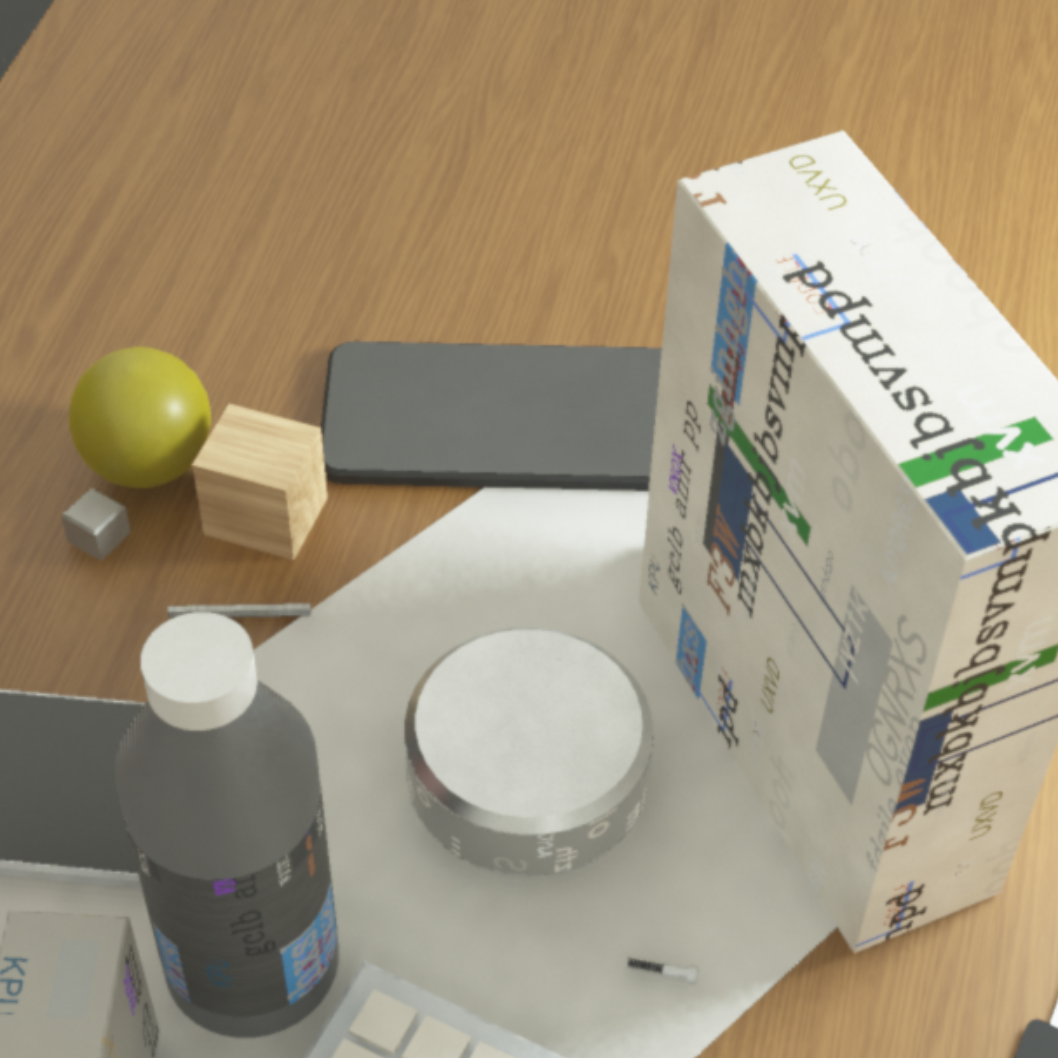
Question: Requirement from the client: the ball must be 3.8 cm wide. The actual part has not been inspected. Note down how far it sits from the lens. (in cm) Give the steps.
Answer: True span ≈ 5.2 cm
Edges: (78, 387), (201, 448)
Apparent span = sqrt((201 - 78)^2 + (448 - 387)^2) = 137 px
Focal length ≈ 2050 px
Distance = focal length * true span / apparent span = 2050 * 5.2 / 137 = 77.8 cm
